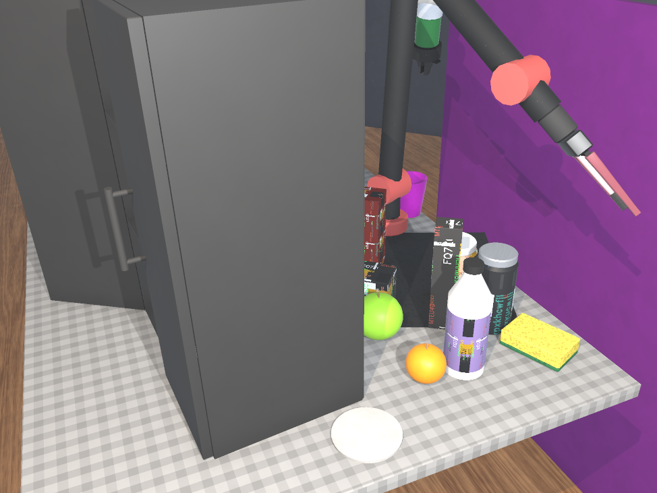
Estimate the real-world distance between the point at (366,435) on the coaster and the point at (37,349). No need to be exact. 0.6 metres
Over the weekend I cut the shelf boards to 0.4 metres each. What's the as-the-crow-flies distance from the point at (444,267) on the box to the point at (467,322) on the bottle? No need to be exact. 0.13 metres
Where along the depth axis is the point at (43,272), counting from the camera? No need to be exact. 1.18 metres
